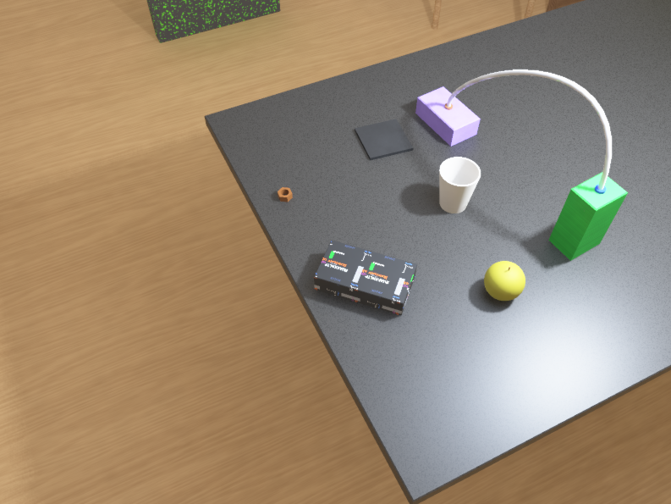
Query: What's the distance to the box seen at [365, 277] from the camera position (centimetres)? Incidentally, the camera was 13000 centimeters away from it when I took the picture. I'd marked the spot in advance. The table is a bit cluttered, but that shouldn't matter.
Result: About 106.4 centimeters, going by the photo. Is 13000 centimeters a typo?
